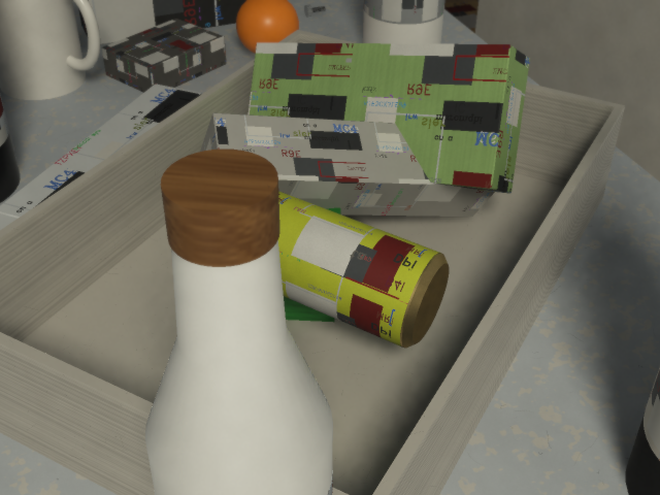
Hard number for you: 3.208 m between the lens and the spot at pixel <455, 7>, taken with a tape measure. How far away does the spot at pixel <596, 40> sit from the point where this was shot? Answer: 0.957 m from the camera.
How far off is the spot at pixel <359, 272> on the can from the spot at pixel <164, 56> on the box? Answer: It comes to 0.39 m.
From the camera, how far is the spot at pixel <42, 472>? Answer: 0.415 m from the camera.
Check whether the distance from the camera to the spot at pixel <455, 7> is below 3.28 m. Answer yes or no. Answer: Yes.
